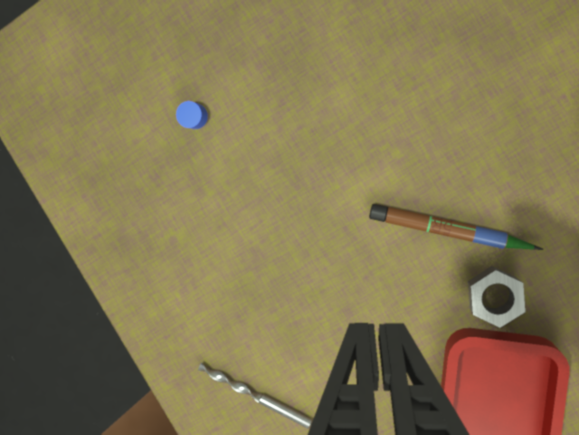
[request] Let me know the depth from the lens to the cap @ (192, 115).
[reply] 14.9in
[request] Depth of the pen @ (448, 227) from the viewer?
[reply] 14in
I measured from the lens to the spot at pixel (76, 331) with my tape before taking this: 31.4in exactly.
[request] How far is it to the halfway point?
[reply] 15.7in
